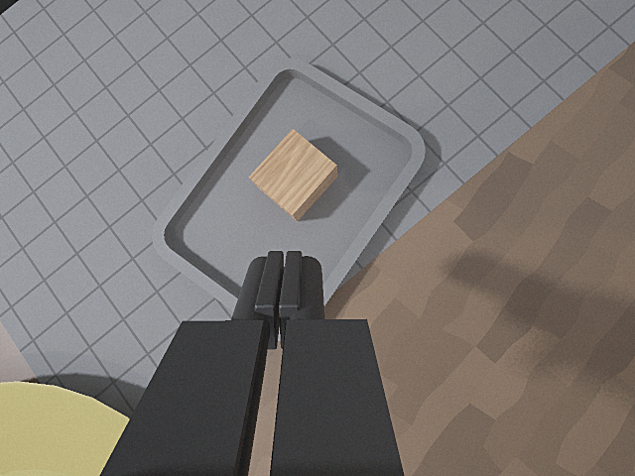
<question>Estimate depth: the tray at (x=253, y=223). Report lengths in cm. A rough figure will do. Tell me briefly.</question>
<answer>24 cm from the camera.</answer>
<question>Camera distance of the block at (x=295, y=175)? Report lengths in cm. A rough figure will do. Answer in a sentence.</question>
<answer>I'd say 22 cm.</answer>
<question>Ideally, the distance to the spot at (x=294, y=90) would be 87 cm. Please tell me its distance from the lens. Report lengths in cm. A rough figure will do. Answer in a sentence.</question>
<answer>It's about 25 cm away.</answer>
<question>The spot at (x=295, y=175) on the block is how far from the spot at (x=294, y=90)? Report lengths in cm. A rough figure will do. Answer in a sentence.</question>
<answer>They're about 7 cm apart.</answer>
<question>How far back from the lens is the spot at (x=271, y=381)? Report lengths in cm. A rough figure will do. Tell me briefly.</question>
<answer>23 cm.</answer>
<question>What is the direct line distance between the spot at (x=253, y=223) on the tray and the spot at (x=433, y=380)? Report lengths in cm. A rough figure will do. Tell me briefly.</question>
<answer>roughly 15 cm</answer>
